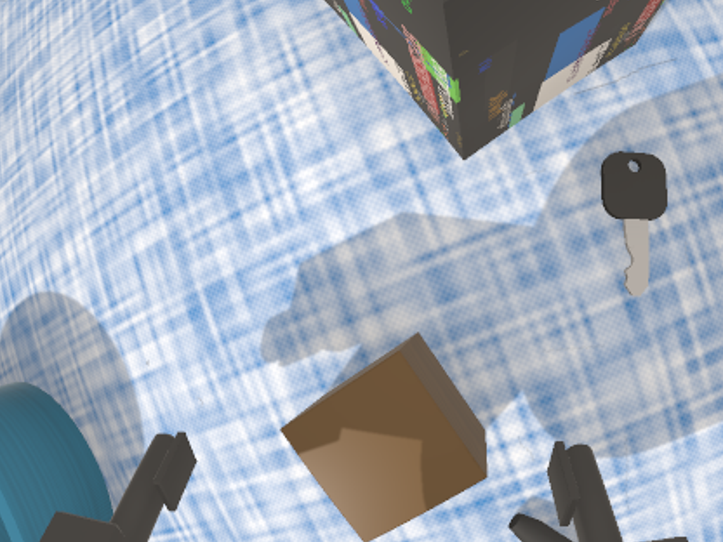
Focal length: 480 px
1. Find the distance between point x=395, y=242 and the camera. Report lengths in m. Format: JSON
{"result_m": 0.135}
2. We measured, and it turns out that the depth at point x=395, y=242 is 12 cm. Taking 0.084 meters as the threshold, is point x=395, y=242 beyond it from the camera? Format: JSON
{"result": true}
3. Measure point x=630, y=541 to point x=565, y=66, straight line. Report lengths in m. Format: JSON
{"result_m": 0.124}
